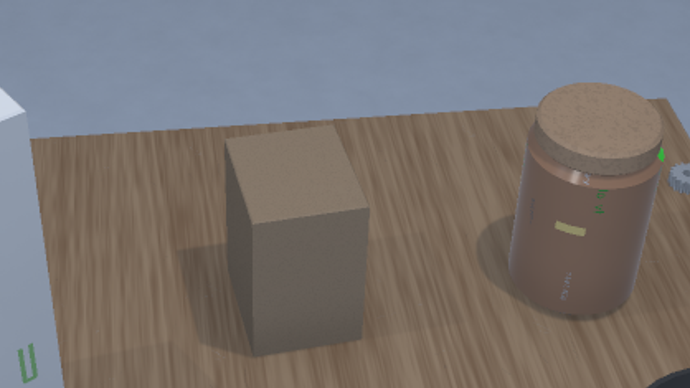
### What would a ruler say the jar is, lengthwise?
130 mm

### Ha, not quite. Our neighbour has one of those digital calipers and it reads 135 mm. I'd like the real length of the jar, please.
135 mm

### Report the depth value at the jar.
742 mm

